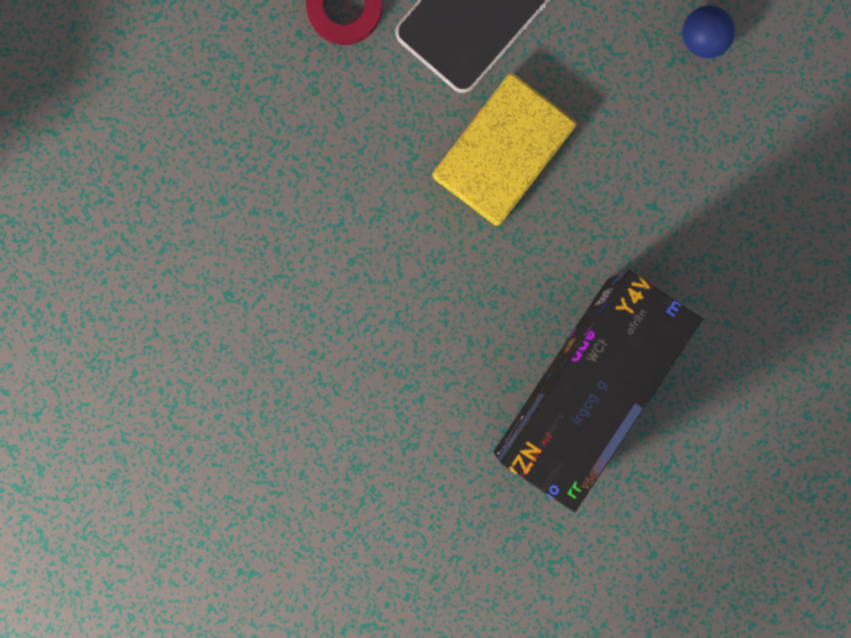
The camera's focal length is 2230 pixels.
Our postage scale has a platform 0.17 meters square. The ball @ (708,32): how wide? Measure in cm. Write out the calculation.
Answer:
Depth ≈ 167.1 cm
Edge pixels: (690, 13), (726, 49)
Size in the image = √((726 − 690)² + (49 − 13)²) = 51 px
Real size = depth × size in the image ÷ focal length = 167.1 × 51 ÷ 2230 = 3.8 cm
